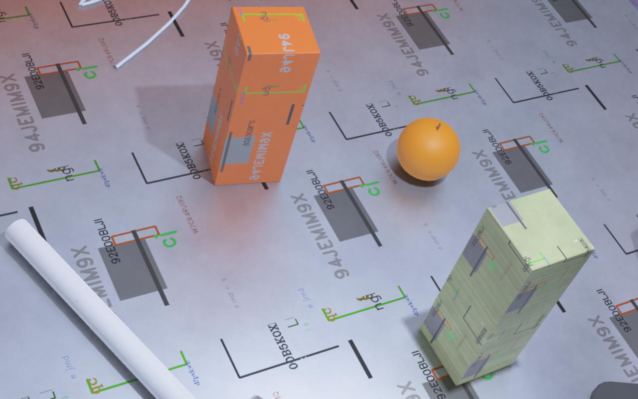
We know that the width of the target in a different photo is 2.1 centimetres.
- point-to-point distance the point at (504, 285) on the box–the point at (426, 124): 29.1 centimetres
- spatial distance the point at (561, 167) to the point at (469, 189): 13.6 centimetres
